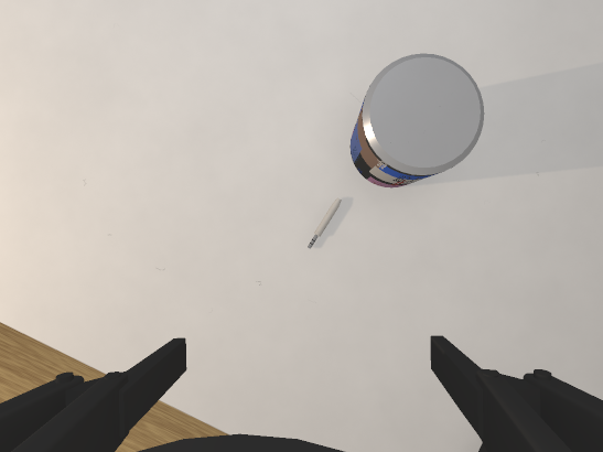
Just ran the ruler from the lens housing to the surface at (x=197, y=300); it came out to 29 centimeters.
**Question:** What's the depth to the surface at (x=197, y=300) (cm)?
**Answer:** 29 cm.

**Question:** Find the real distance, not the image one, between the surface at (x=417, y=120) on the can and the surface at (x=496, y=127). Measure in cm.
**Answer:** 13 cm.

